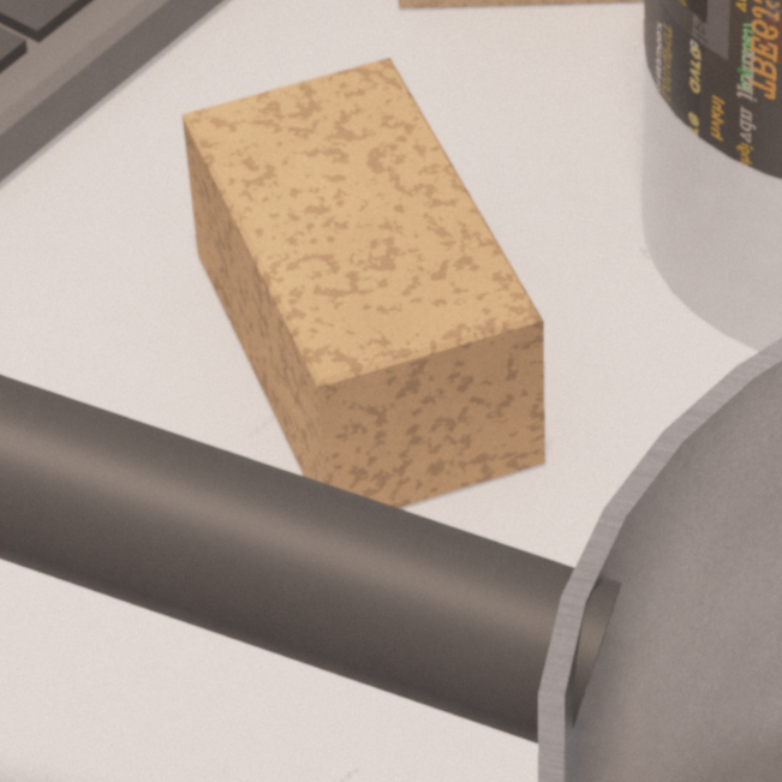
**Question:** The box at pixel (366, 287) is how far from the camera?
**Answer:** The camera is 20.3 in from the box at pixel (366, 287).

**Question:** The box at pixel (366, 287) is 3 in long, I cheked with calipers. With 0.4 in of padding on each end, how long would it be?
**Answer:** That would be 3.8 in.

